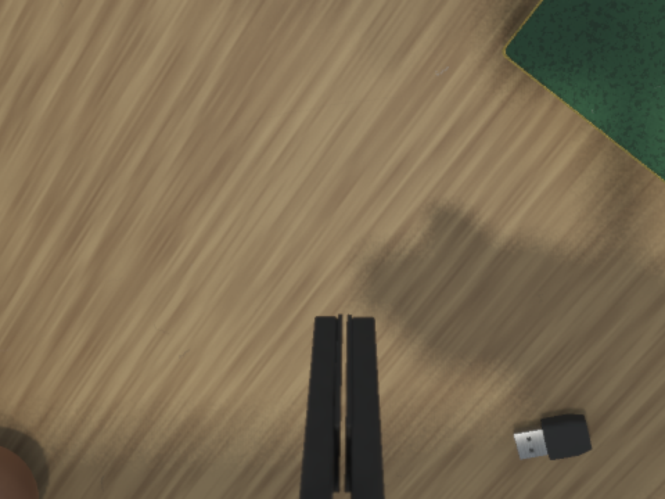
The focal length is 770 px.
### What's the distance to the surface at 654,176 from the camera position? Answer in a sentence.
I'd say 290 mm.

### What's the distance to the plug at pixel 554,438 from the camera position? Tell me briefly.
About 312 mm from the camera.

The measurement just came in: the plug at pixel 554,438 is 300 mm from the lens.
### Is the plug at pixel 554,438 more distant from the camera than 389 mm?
nope

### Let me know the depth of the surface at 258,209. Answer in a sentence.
The camera is 307 mm from the surface at 258,209.

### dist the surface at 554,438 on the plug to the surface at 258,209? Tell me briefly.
Straight line: 148 mm.

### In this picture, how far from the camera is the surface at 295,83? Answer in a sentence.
It's 293 mm away.

